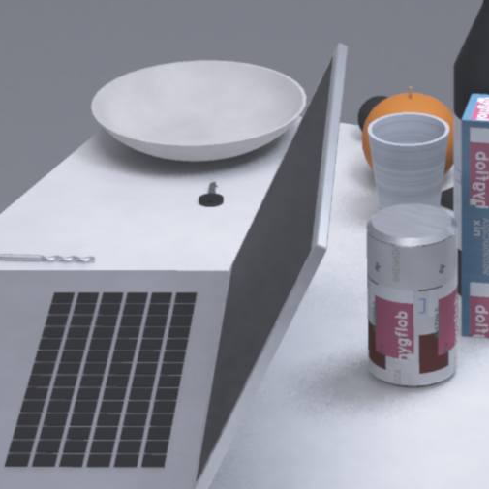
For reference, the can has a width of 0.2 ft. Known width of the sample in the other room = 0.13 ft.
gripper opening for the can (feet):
0.2
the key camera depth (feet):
7.4
